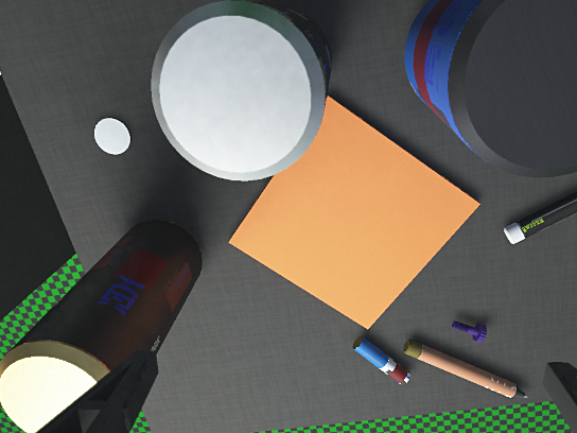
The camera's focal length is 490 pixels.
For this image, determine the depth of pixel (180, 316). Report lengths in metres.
About 0.339 m

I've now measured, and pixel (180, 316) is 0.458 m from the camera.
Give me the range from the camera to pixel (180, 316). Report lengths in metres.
0.458 m

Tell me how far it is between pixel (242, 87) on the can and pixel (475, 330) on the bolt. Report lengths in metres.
About 0.326 m

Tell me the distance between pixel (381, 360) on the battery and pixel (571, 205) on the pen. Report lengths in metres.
About 0.203 m

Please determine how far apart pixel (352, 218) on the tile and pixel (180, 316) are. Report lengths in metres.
About 0.187 m

